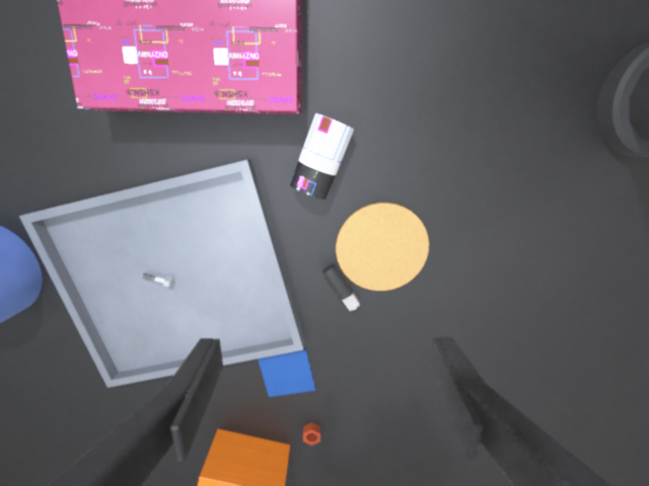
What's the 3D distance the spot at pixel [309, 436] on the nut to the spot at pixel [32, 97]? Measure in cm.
42.3 centimeters

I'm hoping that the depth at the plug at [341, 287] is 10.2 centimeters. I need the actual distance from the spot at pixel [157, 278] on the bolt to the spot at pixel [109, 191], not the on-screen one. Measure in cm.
9 centimeters

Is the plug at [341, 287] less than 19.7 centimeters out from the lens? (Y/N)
N

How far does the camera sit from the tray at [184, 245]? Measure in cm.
32.5 centimeters

